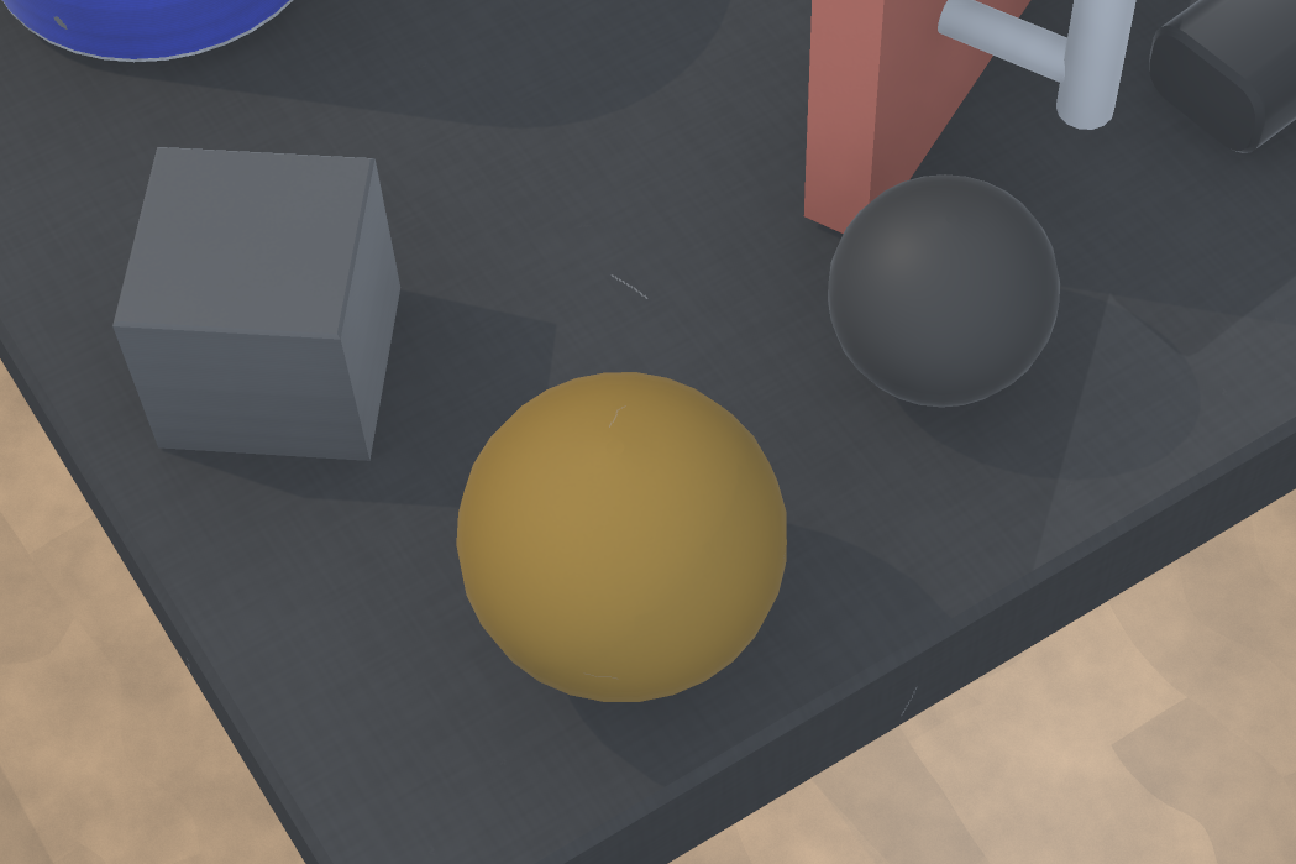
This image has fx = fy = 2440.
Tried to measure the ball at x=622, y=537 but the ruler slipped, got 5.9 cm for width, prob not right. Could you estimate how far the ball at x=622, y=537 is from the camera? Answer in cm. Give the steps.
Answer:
Real size ≈ 5.5 cm
Opposite edges: (457, 537), (786, 537)
Size in pixels = 786 − 457 = 329 px
Depth = focal length × real size ÷ size in pixels = 2440 × 5.5 ÷ 329 = 40.8 cm
